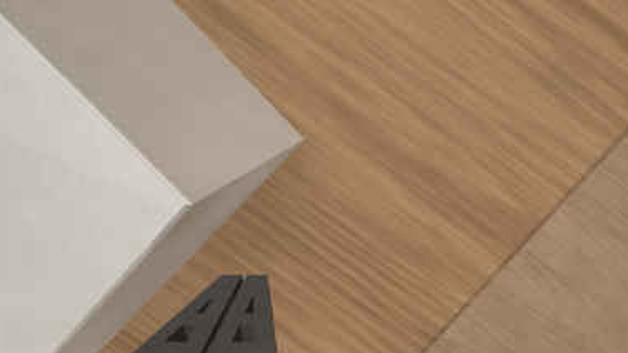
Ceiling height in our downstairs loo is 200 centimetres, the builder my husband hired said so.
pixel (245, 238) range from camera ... 16.4 centimetres
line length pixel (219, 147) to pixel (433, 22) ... 6 centimetres
